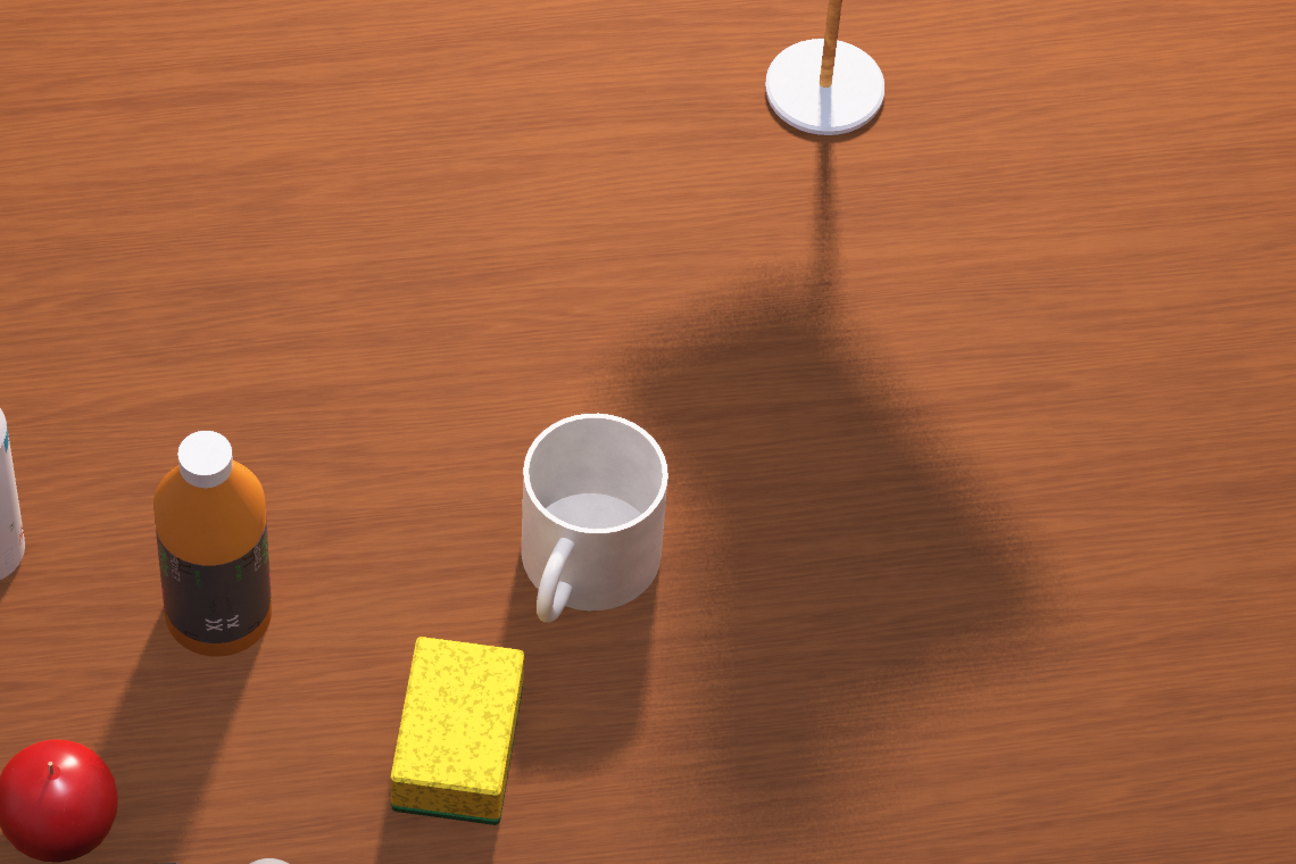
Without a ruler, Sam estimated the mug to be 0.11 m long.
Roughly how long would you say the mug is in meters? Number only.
0.12
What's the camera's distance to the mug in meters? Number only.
2.46
